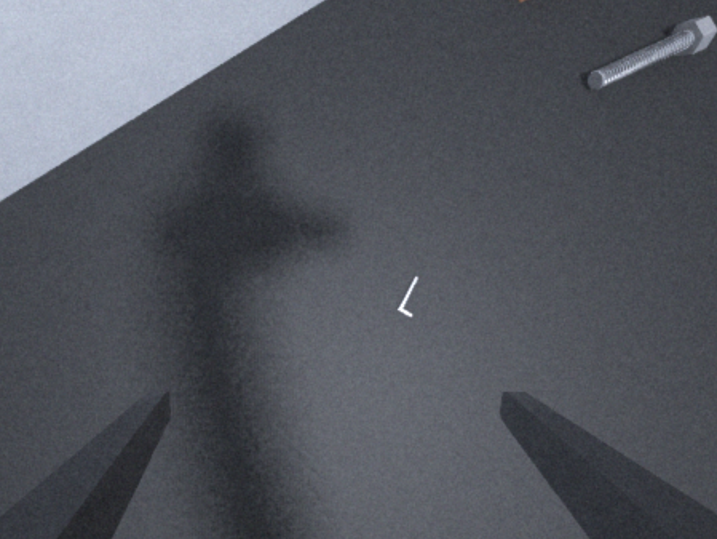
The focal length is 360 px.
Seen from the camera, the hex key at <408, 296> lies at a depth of 32.3 centimeters.
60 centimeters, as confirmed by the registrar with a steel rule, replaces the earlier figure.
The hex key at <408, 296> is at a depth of 60 centimeters.
